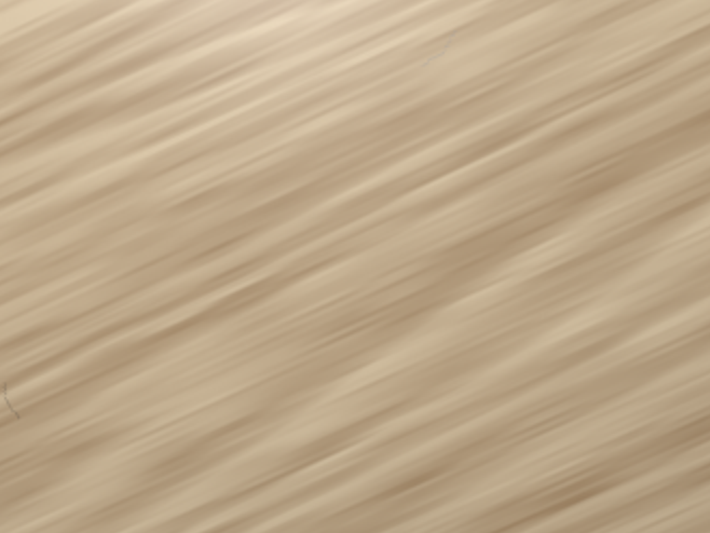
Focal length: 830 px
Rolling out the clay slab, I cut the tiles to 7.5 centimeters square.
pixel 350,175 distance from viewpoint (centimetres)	27.1
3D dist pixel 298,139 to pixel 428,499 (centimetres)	12.6
